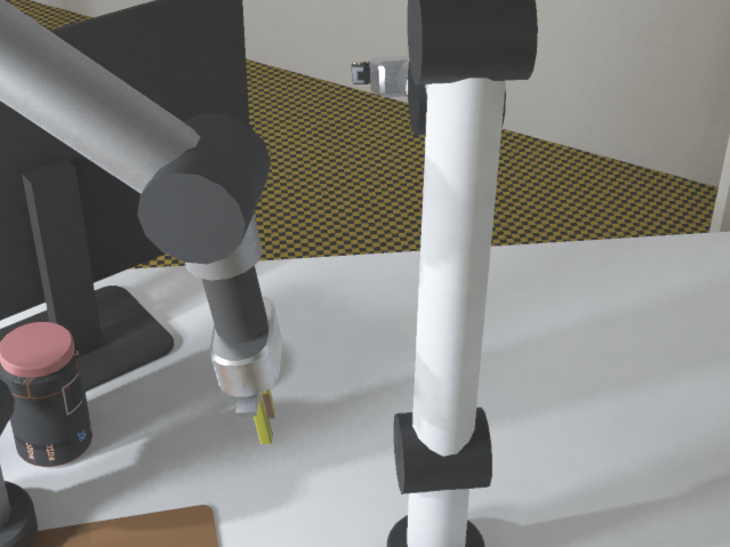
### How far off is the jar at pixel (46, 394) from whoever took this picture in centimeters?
134.3 cm.

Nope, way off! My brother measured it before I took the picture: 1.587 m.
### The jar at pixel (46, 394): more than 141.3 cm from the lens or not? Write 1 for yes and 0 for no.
1

